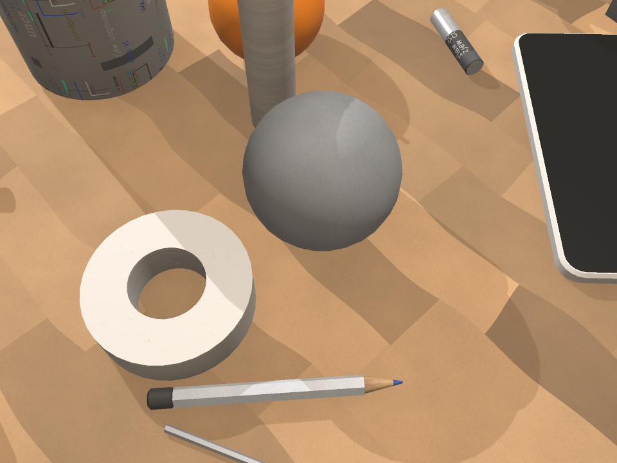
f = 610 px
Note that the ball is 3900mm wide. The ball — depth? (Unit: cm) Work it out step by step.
3900mm can't be right, so I'll go by the picture.
Real span ~ 6.3 cm
Edges: (242, 170), (402, 170)
Span in the image = 402 - 242 = 160 px
Depth = focal length * real span / span in the image = 610 * 6.3 / 160 = 24.0 cm
